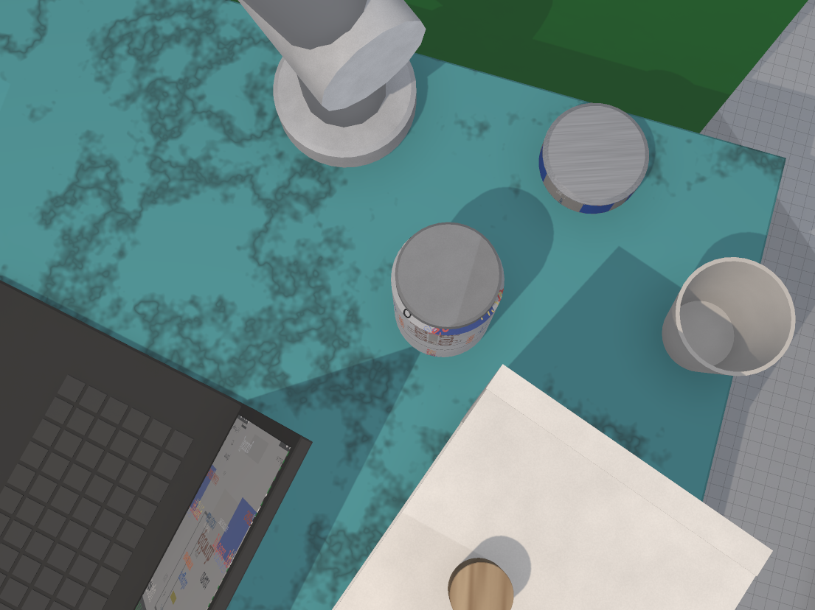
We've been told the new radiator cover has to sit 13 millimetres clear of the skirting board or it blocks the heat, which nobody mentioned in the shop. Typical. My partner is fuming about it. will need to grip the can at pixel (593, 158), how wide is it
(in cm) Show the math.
Depth: about 83.7 cm
Endpoints: (544, 139), (644, 177)
Apparent span = sqrt((644 - 544)^2 + (177 - 139)^2) = 107 px
Focal length: about 1060 px
Real span = depth * apparent span / focal length = 83.7 * 107 / 1060 = 8.4 cm
